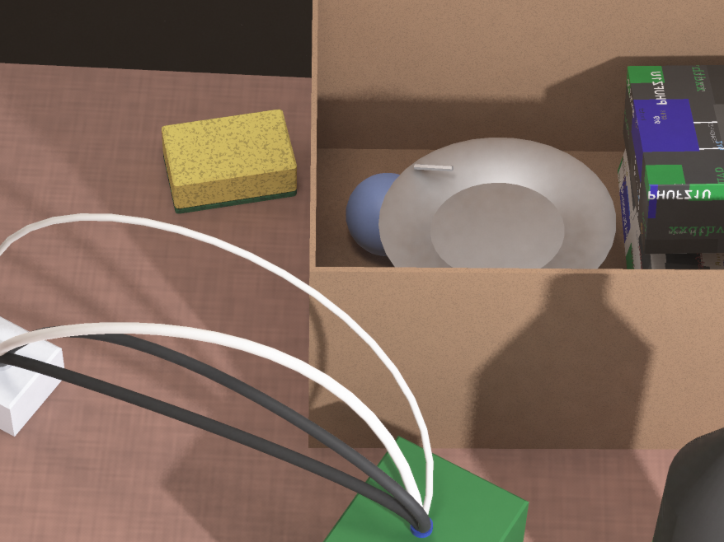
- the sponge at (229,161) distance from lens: 6.2 feet.
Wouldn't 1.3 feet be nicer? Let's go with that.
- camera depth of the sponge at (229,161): 6.2 feet.
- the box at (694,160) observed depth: 5.8 feet.
